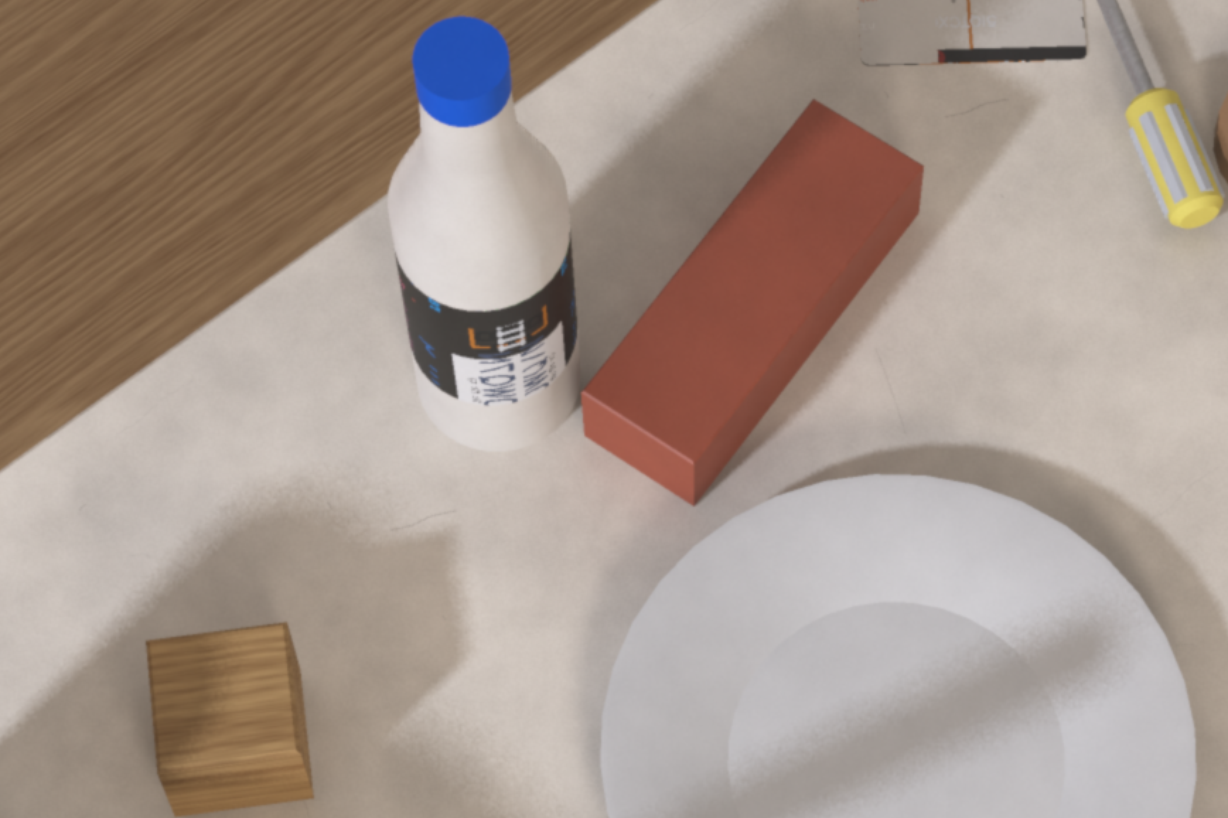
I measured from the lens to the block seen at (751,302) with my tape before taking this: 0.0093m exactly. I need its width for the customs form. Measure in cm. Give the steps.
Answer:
0.0093m can't be right, so I'll go by the picture.
Depth ≈ 135.2 cm
Opposite edges: (692, 253), (815, 347)
Apparent span = √((815 - 692)² + (347 - 253)²) = 155 px
Focal length ≈ 3740 px
True span = depth × apparent span / focal length = 135.2 × 155 / 3740 = 5.6 cm
